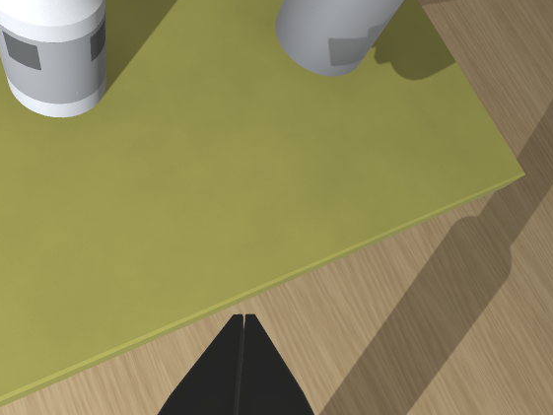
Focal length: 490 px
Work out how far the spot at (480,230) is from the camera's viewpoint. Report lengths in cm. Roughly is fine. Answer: Somewhere near 118 centimetres.
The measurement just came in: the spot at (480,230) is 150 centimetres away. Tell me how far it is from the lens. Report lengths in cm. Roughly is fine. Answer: That's 150 centimetres.
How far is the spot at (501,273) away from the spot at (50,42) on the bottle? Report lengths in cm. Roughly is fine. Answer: It comes to 144 centimetres.
